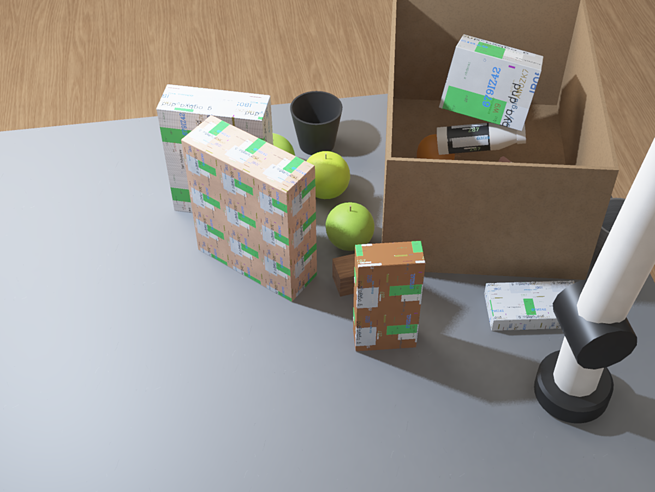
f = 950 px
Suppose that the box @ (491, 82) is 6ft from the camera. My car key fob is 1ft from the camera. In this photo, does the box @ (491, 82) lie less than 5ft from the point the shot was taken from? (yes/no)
no
